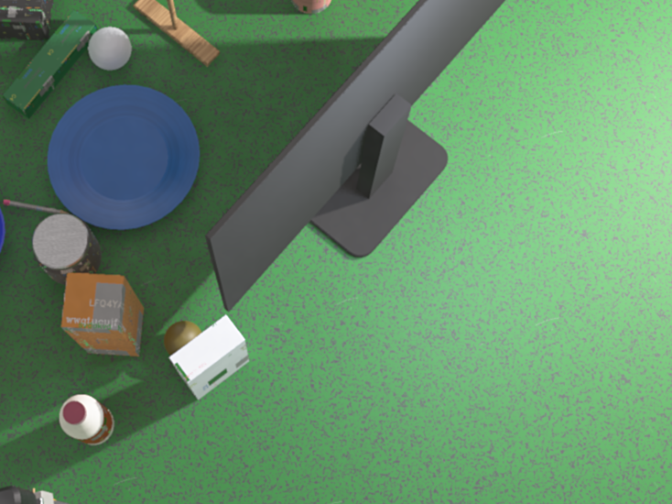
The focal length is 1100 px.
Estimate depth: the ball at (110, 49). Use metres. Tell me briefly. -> 1.68 metres, roughly.
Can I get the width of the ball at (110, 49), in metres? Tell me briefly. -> 0.07 metres, roughly.
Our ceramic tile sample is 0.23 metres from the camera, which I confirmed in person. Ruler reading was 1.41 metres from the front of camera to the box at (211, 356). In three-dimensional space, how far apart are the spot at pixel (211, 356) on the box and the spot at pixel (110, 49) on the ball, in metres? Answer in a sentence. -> It comes to 0.53 metres.
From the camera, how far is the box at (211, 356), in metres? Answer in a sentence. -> The stated value is 1.41 metres.
